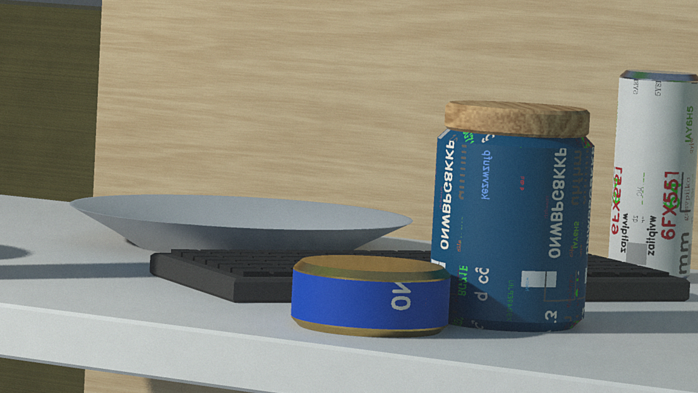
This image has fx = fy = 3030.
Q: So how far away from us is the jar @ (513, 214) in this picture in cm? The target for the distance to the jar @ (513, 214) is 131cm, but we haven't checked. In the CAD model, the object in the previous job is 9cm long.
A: 164cm
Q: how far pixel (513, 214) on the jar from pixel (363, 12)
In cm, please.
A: 76cm
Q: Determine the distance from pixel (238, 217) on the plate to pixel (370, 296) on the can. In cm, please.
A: 51cm
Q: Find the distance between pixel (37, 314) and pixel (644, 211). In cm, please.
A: 46cm
